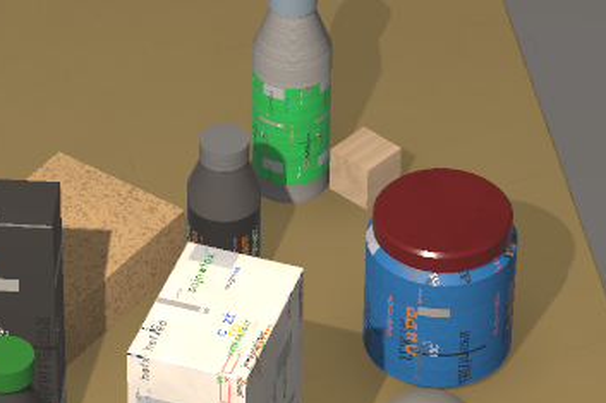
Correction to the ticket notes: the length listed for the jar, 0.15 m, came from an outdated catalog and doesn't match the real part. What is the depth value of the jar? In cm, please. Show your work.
Real size ≈ 12.8 cm
Edges: (435, 387), (444, 169)
Size in pixels = √((444 − 435)² + (387 − 169)²) = 218 px
Focal length ≈ 4250 px
Distance = focal length × real size / size in pixels = 4250 × 12.8 / 218 = 249.5 cm
